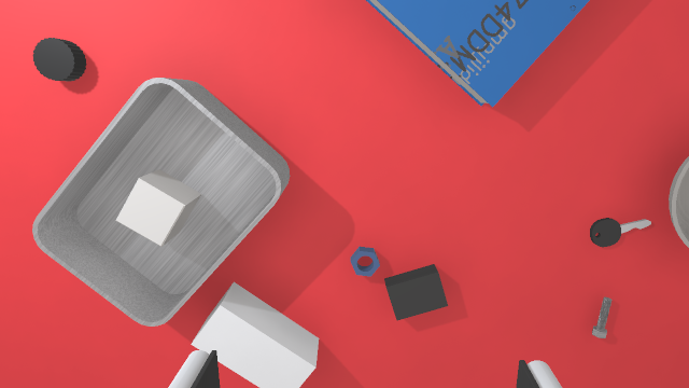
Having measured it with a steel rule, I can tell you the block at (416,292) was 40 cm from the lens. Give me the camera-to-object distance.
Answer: 40 cm
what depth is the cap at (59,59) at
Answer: 35.5 cm
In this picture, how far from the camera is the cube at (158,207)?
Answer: 35.3 cm
